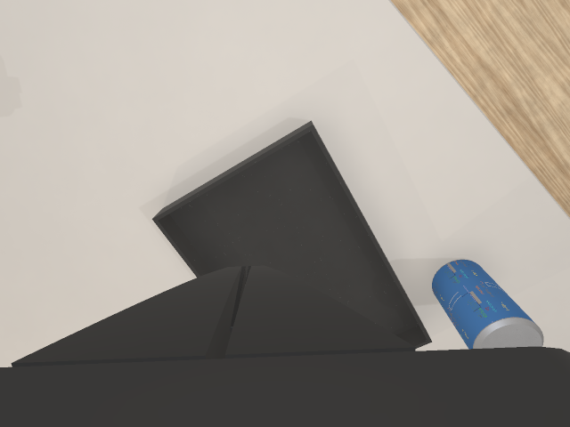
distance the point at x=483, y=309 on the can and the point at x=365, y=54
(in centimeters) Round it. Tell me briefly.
My estimate is 28 centimeters.

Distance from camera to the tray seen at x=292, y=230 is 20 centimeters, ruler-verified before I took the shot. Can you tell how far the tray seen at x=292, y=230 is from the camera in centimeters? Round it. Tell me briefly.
It's 20 centimeters away.

